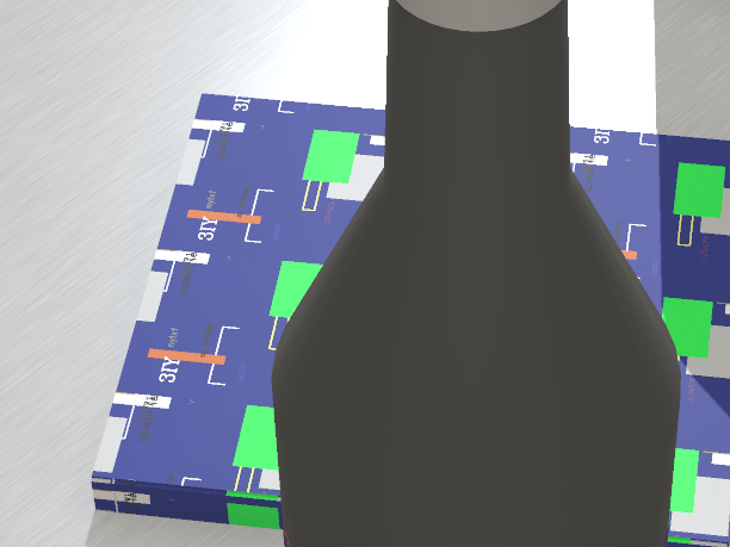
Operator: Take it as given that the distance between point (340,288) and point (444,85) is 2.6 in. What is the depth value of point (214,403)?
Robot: 31.8 in
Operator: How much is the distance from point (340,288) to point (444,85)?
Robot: 2.6 in
